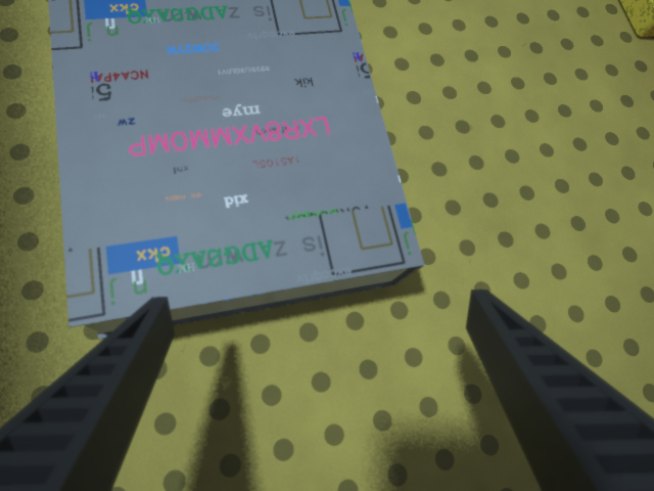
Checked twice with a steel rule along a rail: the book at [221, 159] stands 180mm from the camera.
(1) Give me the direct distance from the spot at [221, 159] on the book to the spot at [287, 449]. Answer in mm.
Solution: 118mm.
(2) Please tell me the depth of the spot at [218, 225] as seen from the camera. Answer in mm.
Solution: 172mm.
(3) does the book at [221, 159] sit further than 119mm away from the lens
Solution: Yes.
